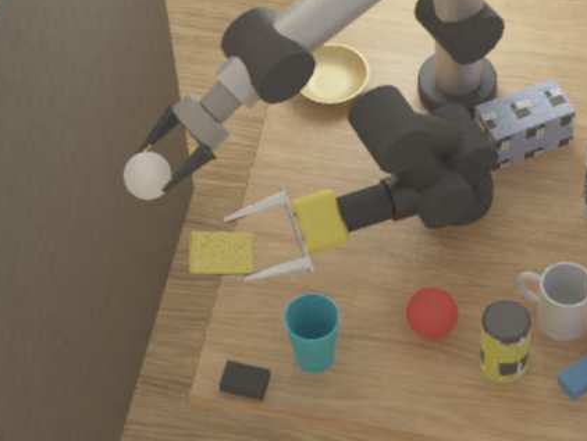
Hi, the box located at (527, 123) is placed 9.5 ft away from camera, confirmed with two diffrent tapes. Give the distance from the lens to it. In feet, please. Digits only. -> 9.5
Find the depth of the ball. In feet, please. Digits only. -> 8.9
